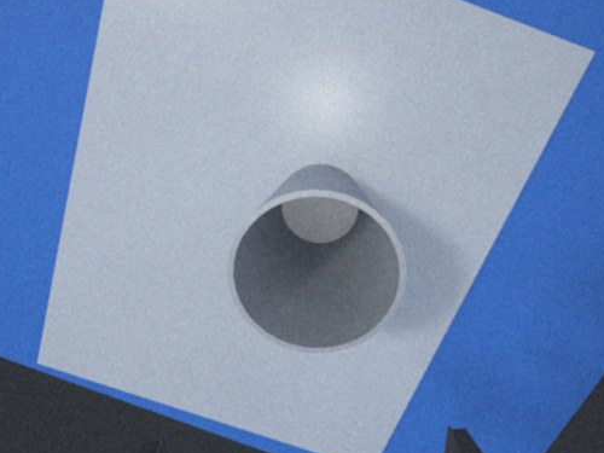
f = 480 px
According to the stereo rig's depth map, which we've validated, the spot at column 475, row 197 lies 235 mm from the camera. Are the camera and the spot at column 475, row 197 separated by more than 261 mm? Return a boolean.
false
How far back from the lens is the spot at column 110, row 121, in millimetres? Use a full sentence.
The camera sees the spot at column 110, row 121 at a depth of 232 mm.
